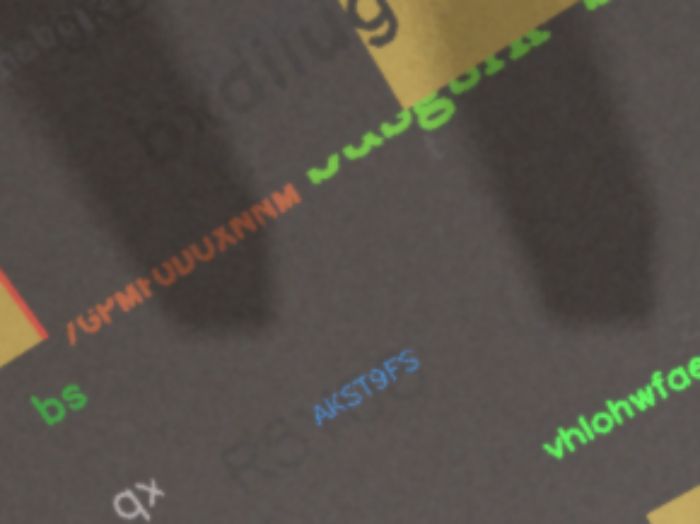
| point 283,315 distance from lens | 0.142m |
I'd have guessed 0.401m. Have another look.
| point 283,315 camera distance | 0.142m |
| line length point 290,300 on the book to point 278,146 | 0.017m |
